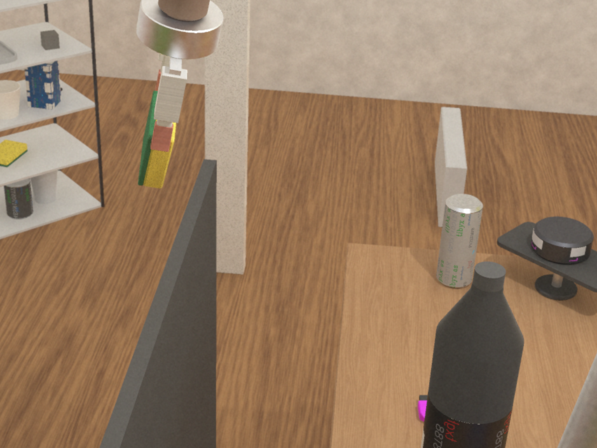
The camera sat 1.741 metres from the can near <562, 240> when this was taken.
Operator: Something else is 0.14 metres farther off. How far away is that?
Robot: 1.881 metres.
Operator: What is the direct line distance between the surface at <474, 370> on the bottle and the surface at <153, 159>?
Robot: 0.469 metres.
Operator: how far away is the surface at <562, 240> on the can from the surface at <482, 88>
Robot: 2.8 metres.
